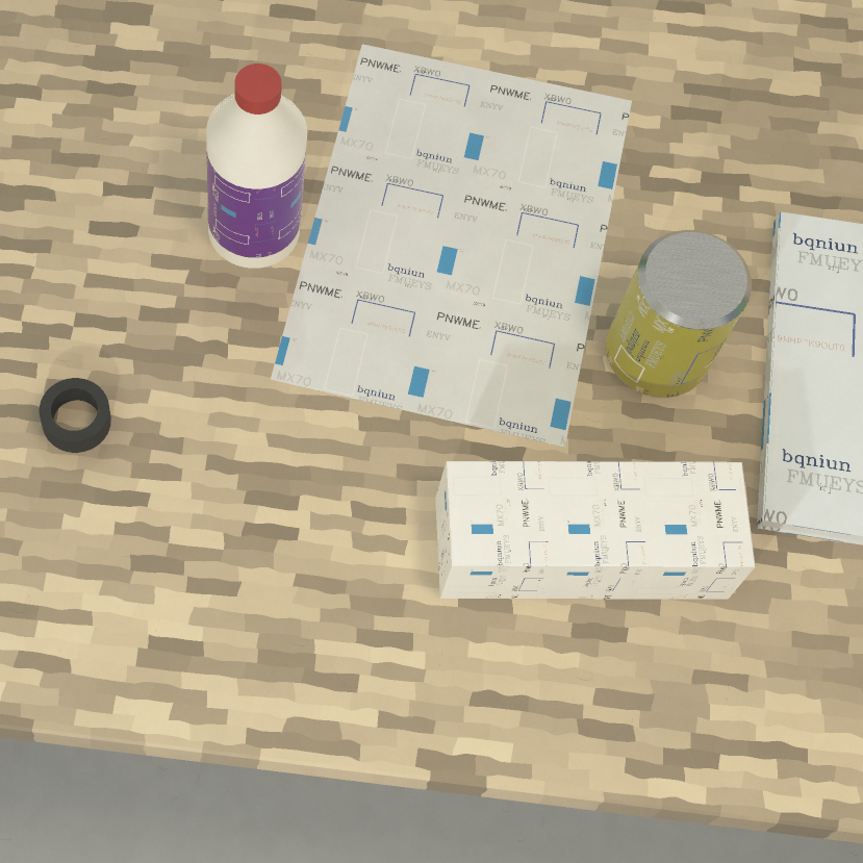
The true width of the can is 72 mm.
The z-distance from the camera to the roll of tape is 1174 mm.
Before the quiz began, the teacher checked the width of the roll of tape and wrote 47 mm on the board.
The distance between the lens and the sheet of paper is 1240 mm.
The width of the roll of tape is 47 mm.
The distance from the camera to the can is 1094 mm.
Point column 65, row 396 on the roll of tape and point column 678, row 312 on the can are 416 mm apart.
